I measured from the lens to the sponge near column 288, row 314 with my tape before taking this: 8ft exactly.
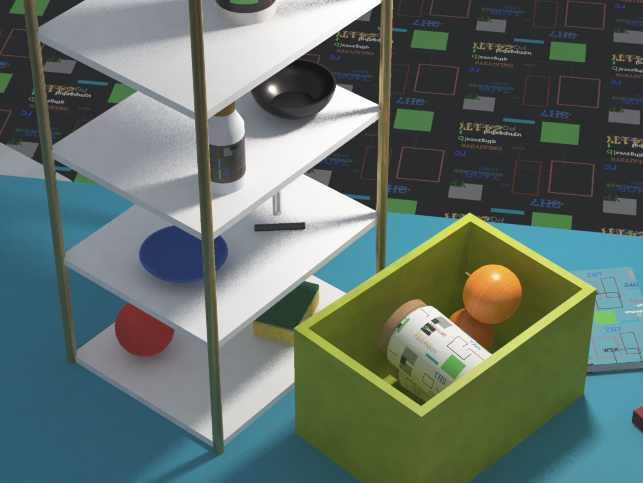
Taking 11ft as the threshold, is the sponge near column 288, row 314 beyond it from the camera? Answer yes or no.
no

